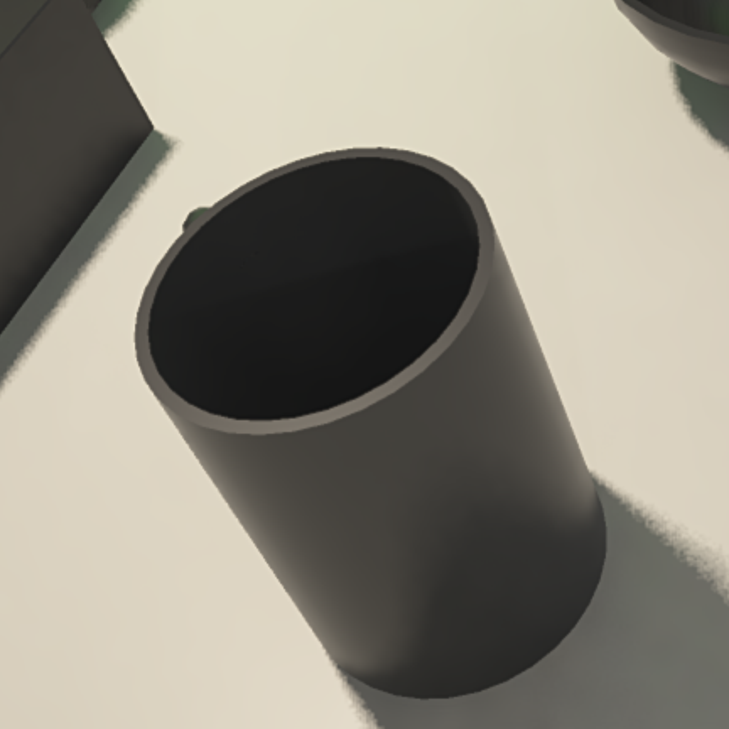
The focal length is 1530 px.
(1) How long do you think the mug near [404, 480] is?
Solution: 0.124 metres.
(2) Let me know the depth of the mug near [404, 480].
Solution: 0.291 metres.
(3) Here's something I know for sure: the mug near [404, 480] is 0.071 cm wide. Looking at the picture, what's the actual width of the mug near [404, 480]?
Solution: 0.071 cm can't be right. It looks like about 0.071 metres.
